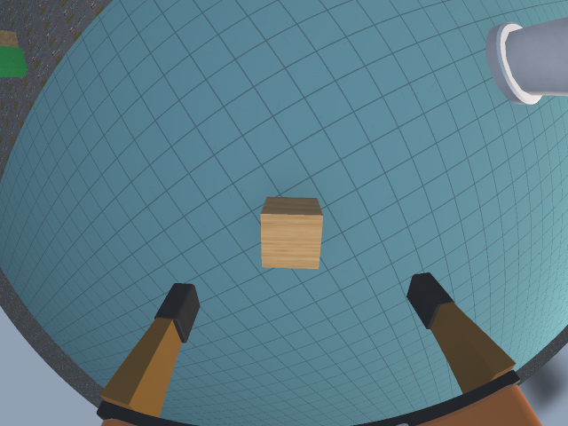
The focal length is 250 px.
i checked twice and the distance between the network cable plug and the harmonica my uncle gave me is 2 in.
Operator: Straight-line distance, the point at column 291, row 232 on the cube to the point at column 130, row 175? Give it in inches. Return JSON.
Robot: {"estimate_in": 6}
